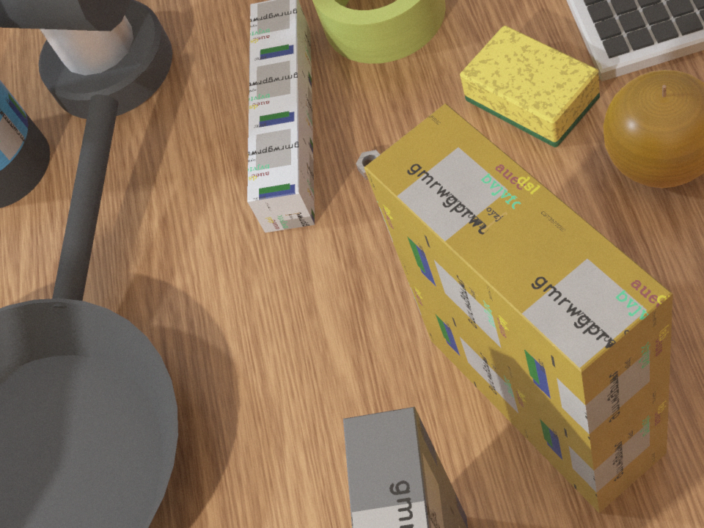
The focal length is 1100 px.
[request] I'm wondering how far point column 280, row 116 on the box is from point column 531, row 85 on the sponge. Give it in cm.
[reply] 19.1 centimetres.
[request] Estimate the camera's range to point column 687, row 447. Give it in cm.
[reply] 69.4 centimetres.
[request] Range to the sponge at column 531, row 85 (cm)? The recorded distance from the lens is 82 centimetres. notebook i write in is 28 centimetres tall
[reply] 82 centimetres.
